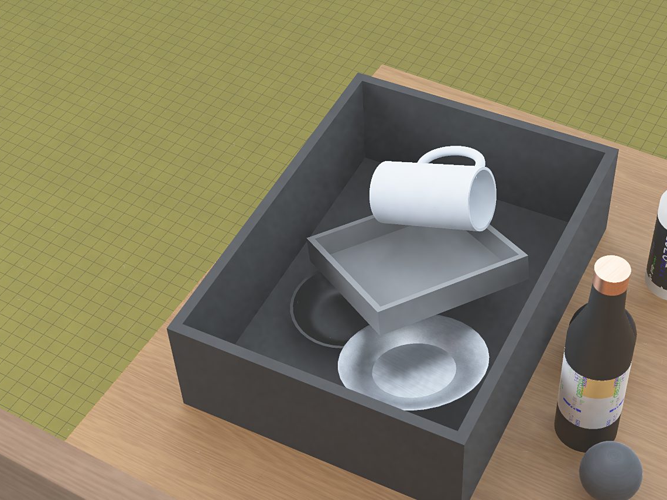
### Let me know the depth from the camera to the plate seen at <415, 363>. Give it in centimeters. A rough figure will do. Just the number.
127

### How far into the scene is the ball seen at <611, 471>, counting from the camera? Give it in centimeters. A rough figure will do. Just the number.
116

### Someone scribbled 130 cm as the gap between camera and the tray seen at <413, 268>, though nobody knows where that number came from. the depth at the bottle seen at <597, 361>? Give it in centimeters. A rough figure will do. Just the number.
113

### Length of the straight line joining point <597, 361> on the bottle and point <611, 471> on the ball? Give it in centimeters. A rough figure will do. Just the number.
11

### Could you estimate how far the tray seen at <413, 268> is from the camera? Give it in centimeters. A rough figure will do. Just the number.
134

